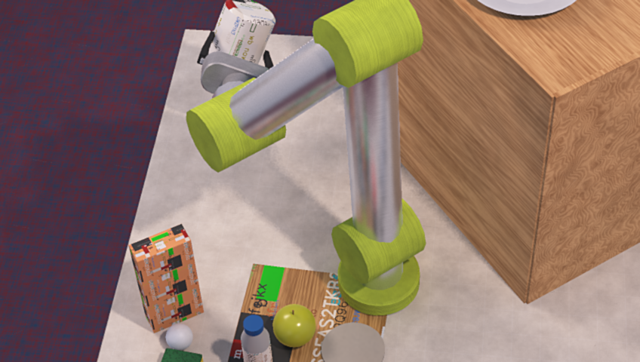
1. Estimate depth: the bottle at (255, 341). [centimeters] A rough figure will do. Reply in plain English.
Roughly 202 centimetres from the viewpoint.
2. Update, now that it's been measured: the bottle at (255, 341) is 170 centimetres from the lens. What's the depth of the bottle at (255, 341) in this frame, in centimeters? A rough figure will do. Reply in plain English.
It's 170 centimetres.
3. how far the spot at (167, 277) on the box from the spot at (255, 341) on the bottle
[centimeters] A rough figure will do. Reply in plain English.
Straight line: 15 centimetres.
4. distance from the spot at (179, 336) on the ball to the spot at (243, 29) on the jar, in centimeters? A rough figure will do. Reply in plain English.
I get 43 centimetres.
